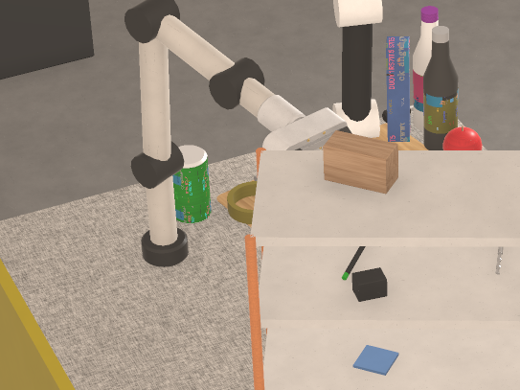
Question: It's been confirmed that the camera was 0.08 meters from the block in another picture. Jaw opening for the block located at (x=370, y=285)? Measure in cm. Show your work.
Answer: Distance from the camera: about 323.2 cm
Edges: (352, 288), (386, 281)
Size in the image = sqrt((386 - 352)^2 + (288 - 281)^2) = 35 px
Focal length: about 2320 px
Real size = distance from the camera * size in the image / focal length = 323.2 * 35 / 2320 = 4.9 cm
